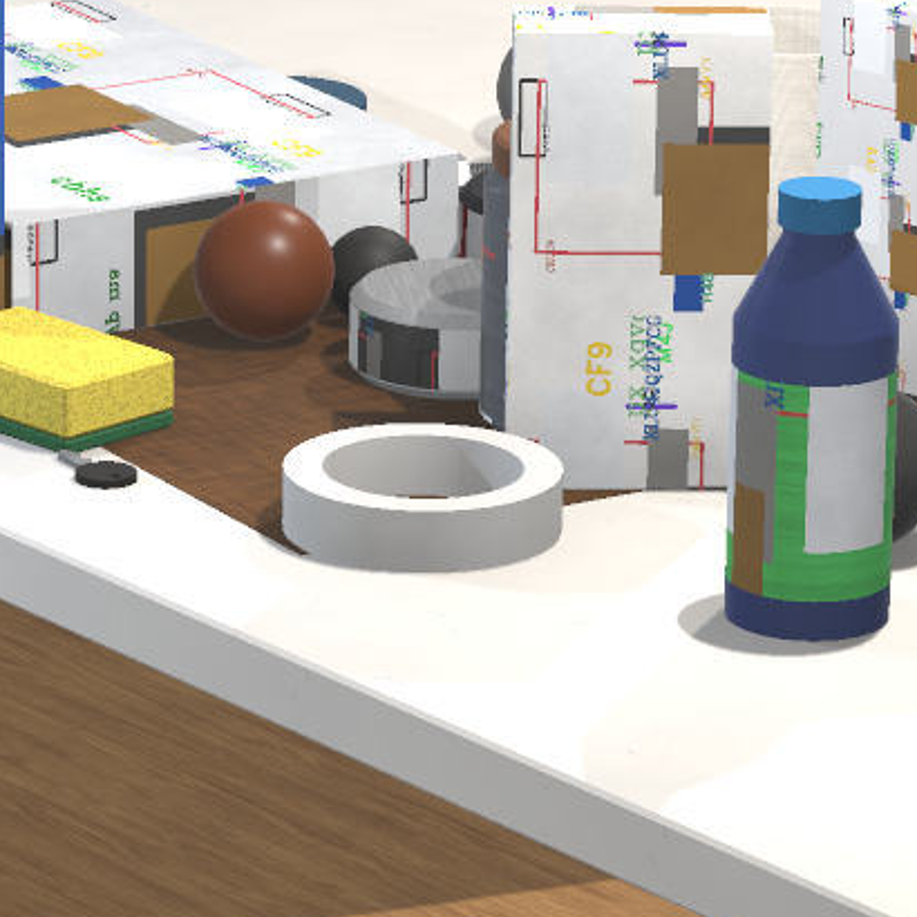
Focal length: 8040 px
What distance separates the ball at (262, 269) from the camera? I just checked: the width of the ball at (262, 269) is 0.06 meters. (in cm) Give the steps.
Real size ~ 6.0 cm (given)
Edge pixels: (195, 270), (332, 270)
Size in pixels = 332 - 195 = 137 px
Depth = focal length * real size / size in pixels = 8040 * 6.0 / 137 = 352.1 cm
